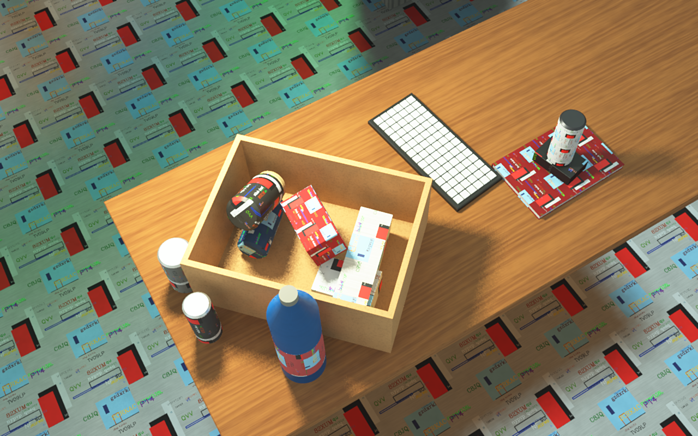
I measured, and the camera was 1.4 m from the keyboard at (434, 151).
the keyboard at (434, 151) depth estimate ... 1.4 m
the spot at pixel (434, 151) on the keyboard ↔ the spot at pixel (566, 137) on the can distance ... 0.24 m
